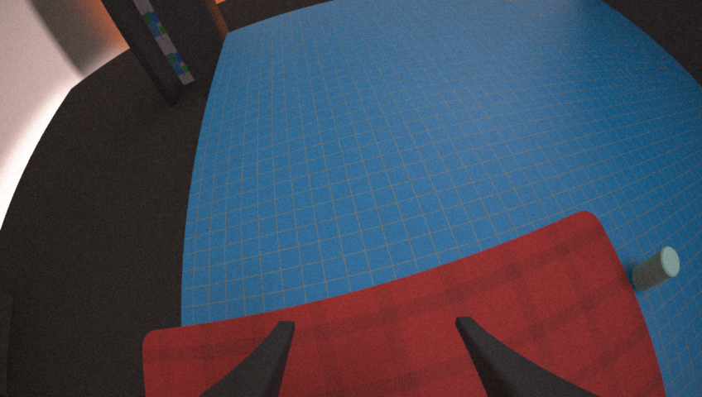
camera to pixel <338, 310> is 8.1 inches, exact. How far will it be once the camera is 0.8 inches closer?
7.3 inches
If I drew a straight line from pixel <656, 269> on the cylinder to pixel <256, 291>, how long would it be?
12.6 inches
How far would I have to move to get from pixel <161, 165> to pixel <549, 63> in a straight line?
72.8 inches
